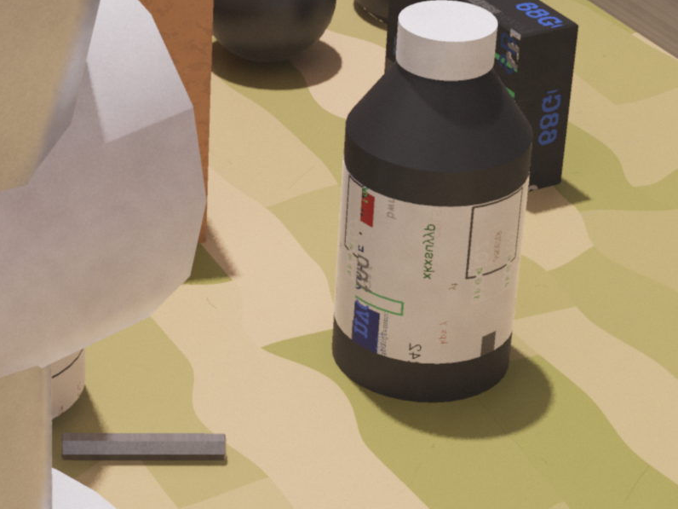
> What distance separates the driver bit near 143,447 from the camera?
Approx. 71 centimetres
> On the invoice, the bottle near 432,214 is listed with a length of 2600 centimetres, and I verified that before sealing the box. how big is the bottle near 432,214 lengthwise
About 12.8 centimetres, going by the photo. Is 2600 centimetres a typo?
